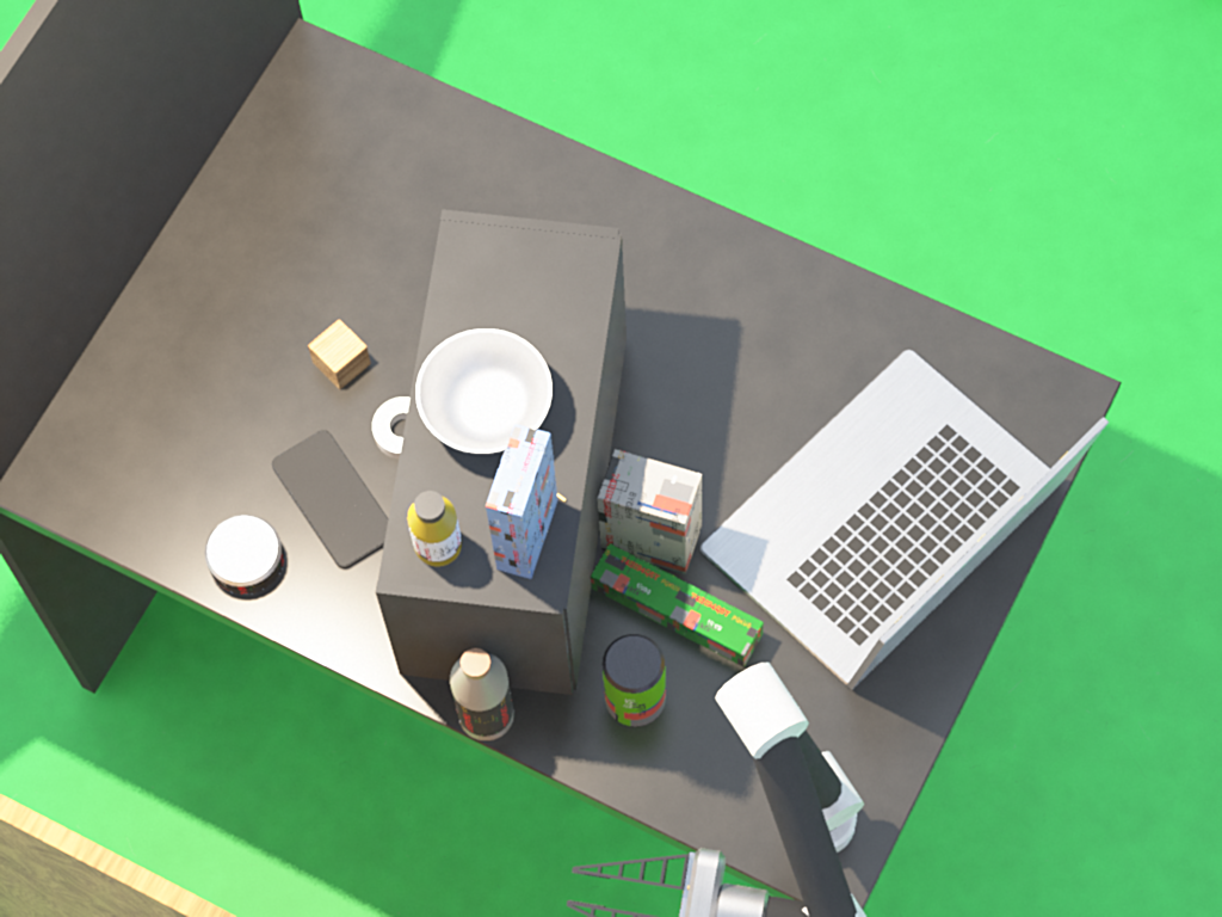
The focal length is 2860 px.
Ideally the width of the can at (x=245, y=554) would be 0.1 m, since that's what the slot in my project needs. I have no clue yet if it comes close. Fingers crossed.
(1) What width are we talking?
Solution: ~0.09 m
